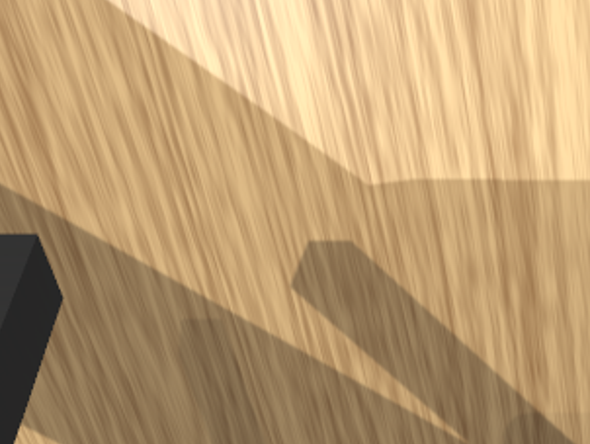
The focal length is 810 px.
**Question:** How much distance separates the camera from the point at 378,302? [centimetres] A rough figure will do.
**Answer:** 19 centimeters

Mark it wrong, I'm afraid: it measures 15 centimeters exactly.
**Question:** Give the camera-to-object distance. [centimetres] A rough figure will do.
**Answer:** 15 centimeters

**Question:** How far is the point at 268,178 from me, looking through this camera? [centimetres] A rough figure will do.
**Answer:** 14 centimeters

